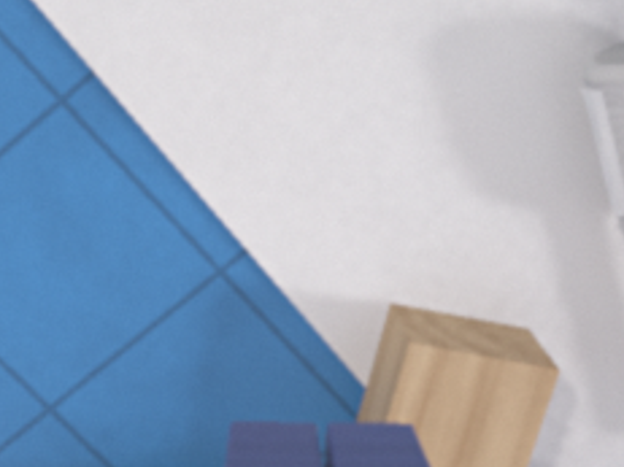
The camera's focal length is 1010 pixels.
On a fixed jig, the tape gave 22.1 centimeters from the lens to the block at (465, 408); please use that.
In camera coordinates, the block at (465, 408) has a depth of 22.1 centimeters.
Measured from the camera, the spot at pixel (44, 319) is 22.6 centimeters away.
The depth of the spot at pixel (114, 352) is 23.1 centimeters.
